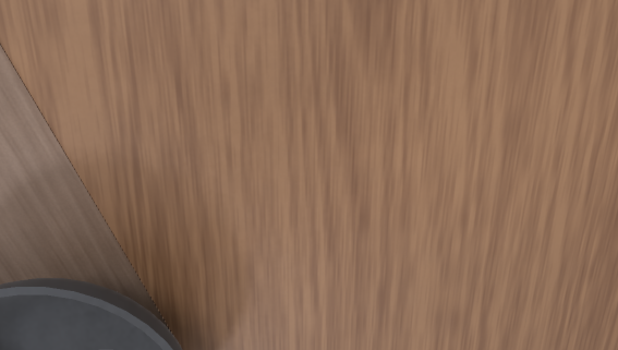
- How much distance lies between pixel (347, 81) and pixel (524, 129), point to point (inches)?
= 2.6
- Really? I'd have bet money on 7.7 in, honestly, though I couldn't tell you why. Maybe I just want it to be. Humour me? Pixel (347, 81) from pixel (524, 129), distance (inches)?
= 2.6
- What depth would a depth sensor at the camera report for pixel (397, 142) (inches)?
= 7.1
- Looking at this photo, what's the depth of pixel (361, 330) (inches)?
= 8.3
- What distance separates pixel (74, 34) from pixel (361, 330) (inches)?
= 6
